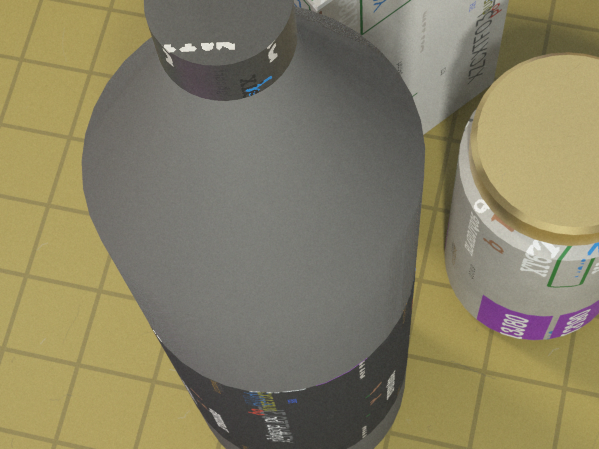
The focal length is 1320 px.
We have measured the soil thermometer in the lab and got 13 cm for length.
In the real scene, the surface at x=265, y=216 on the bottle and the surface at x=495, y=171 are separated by 16.2 cm, point to point.
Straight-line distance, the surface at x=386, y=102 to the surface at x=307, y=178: 3.6 cm.
